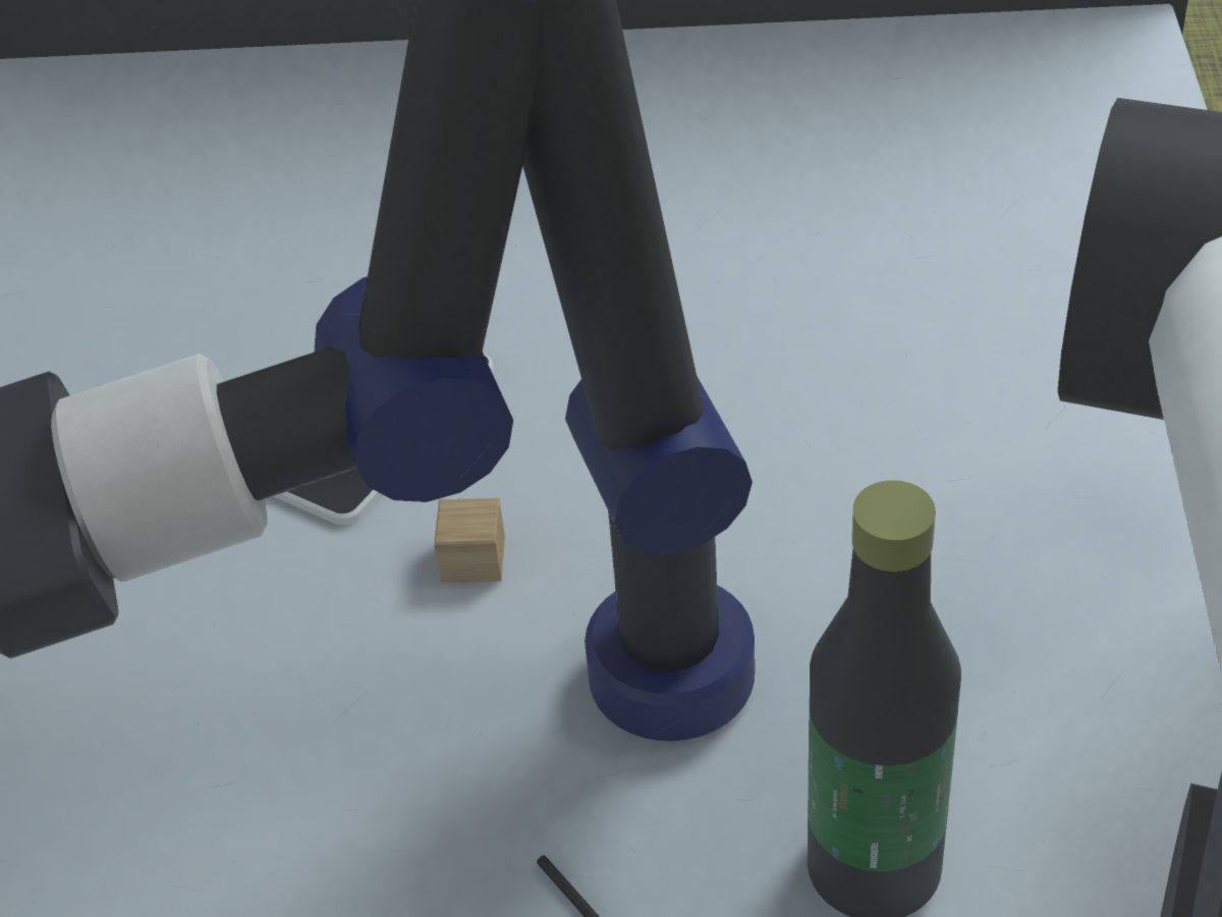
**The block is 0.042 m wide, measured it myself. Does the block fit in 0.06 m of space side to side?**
yes

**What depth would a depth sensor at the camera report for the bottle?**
0.921 m

